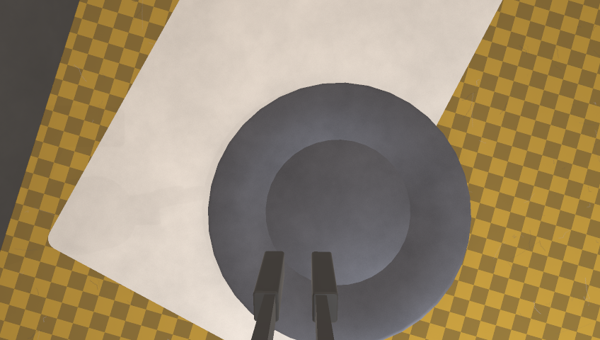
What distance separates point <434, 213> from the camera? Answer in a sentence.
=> Along the camera's viewing axis, point <434, 213> is 32.7 cm out.
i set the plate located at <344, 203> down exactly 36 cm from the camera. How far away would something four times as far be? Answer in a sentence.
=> Going by the figure you gave, it's 144 cm.
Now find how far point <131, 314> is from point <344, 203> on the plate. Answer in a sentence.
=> Point <344, 203> on the plate and point <131, 314> are 27.5 cm apart.
